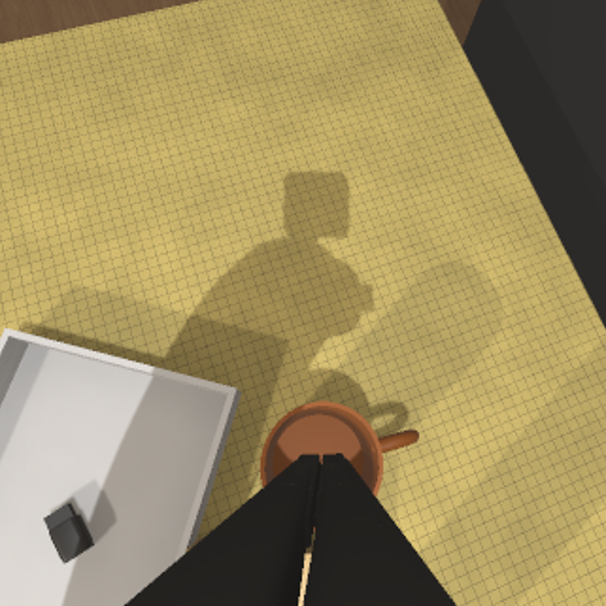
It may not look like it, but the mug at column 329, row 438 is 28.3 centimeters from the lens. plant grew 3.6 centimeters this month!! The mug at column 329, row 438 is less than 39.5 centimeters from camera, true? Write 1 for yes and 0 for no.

1

